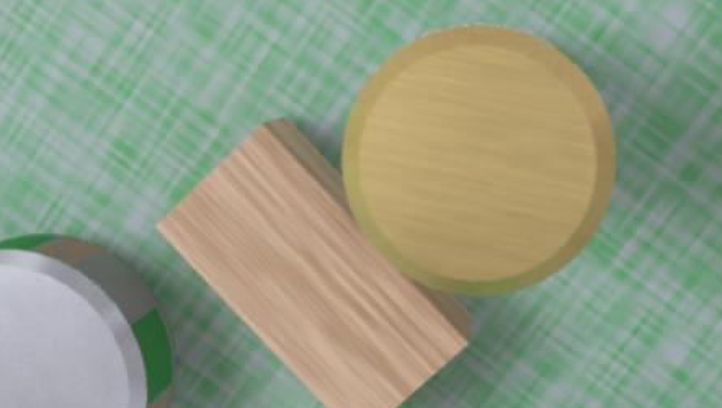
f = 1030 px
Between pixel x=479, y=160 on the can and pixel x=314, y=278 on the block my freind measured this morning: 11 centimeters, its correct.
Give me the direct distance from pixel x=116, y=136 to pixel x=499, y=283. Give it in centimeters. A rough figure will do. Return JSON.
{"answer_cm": 16}
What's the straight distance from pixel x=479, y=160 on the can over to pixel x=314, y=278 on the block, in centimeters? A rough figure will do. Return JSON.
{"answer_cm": 11}
